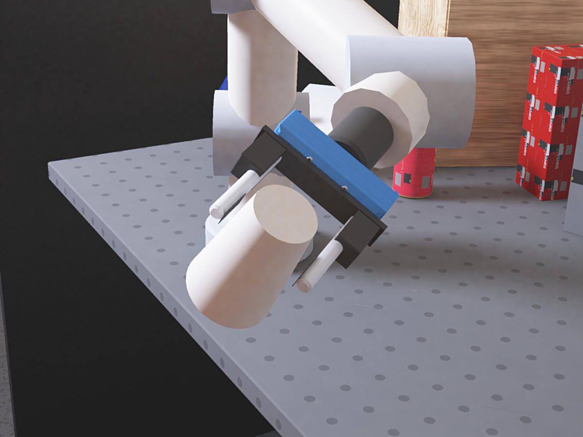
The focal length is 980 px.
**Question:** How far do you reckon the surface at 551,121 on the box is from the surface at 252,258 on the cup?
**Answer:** That's roughly 743 mm.

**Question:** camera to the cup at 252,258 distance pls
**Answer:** 638 mm or so.

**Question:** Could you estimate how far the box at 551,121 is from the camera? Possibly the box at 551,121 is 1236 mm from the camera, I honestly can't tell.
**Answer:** Roughly 1269 mm.

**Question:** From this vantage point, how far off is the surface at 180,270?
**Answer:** It's 1092 mm away.

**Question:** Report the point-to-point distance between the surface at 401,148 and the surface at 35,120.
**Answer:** Close to 1067 mm.

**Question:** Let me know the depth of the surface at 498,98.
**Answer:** The camera is 1381 mm from the surface at 498,98.

